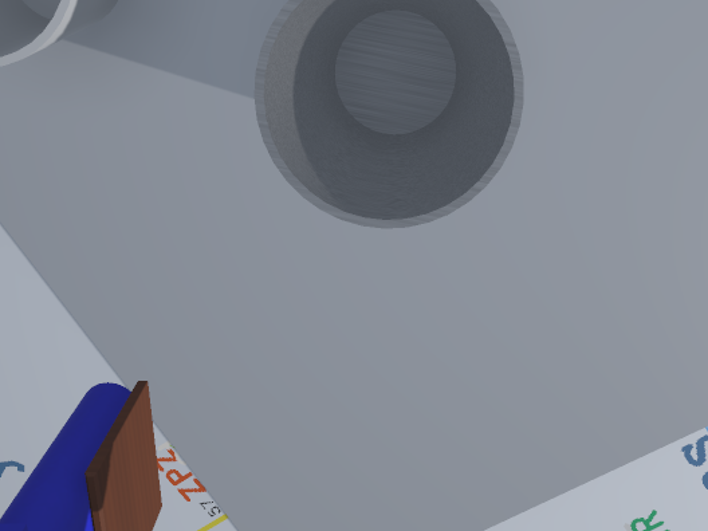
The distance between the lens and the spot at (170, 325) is 38.1 cm.
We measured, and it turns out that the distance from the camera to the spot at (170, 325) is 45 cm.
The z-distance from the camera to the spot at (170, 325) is 45 cm.
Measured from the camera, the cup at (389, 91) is 39.3 cm away.
